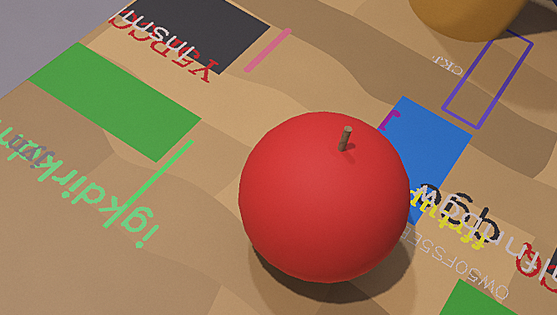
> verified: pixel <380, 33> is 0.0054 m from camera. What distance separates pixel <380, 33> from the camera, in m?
Roughly 0.357 m. The 0.0054 m figure must have the wrong number or unit.
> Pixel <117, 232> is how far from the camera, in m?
The depth is 0.27 m.
